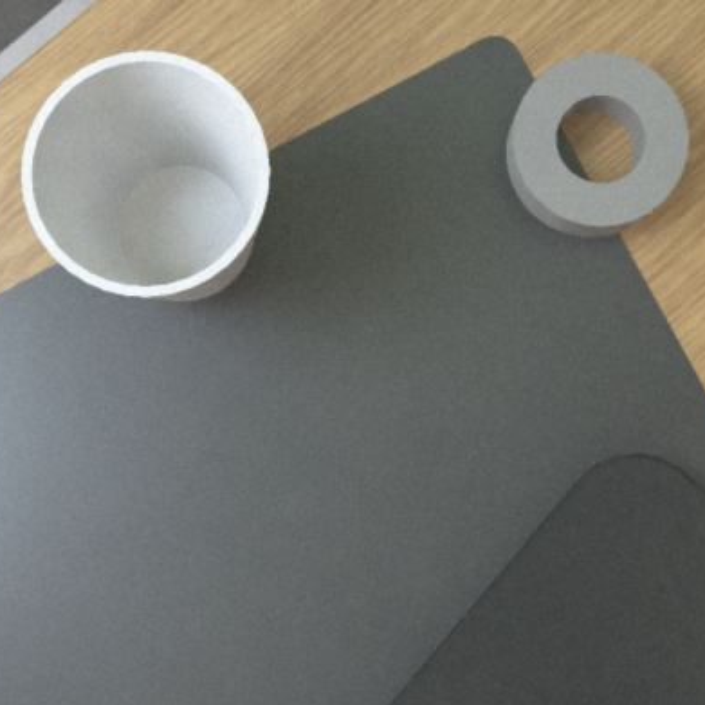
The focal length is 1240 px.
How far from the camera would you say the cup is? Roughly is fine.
46cm
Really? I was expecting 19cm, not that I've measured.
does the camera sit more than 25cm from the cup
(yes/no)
yes
